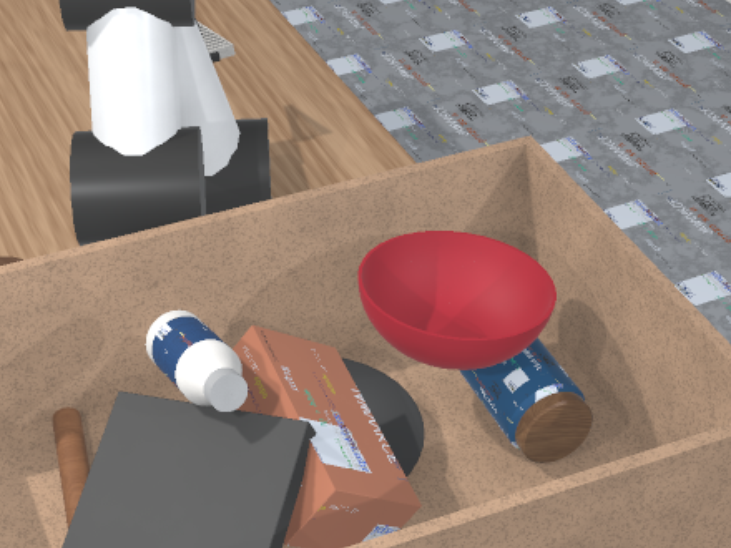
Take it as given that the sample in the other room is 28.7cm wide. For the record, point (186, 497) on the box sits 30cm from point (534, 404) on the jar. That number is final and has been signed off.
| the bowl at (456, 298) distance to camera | 135.5cm |
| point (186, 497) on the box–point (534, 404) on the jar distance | 30cm |
